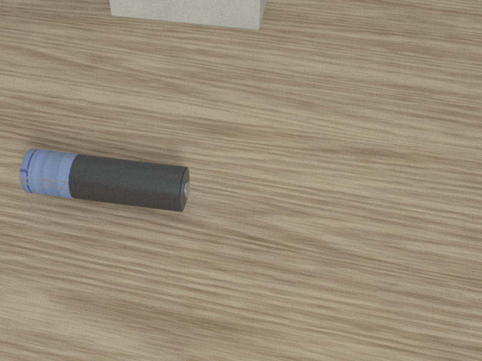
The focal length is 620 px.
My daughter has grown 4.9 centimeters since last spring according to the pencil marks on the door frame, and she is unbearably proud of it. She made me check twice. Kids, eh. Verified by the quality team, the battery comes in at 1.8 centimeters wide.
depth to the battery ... 24.5 centimeters.
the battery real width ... 1.8 centimeters.
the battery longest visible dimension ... 6.9 centimeters.
